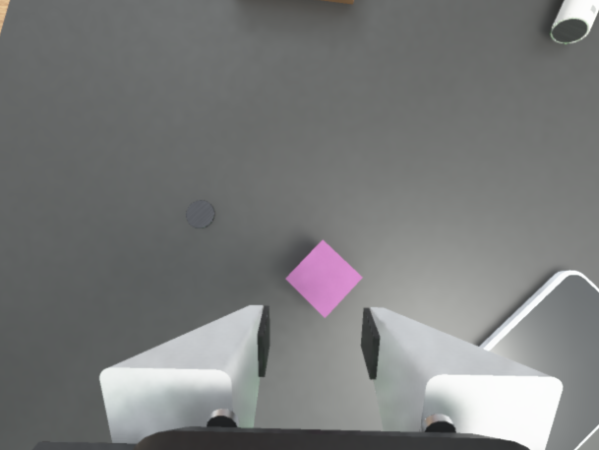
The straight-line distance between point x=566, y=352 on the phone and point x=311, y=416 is 15.2 cm.
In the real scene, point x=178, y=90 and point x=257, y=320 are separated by 20.7 cm, point to point.
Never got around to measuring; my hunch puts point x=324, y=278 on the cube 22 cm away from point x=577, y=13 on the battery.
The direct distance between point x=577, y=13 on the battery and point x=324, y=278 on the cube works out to 23.6 cm.
